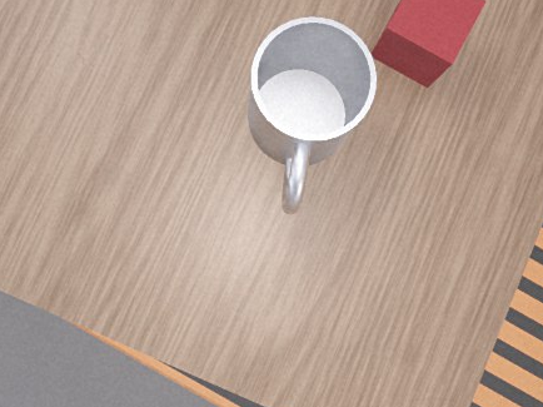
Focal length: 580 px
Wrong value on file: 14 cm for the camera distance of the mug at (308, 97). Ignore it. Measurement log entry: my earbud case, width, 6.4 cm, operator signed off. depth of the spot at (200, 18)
Around 39.1 cm
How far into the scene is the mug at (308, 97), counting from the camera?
Around 38.5 cm
